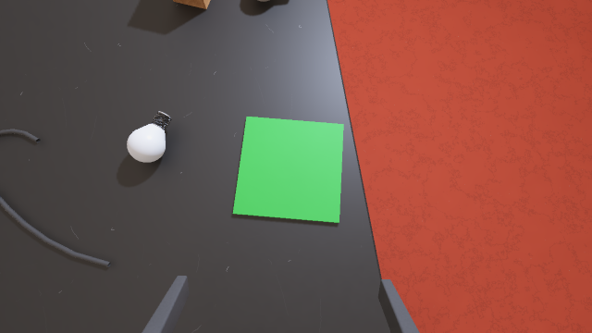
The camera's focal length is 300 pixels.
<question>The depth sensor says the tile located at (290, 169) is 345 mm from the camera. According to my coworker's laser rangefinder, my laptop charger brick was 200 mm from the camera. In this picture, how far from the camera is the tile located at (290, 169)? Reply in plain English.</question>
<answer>Along the camera's viewing axis, the tile located at (290, 169) is 345 mm out.</answer>
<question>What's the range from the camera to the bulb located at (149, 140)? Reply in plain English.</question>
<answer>The depth of the bulb located at (149, 140) is 320 mm.</answer>
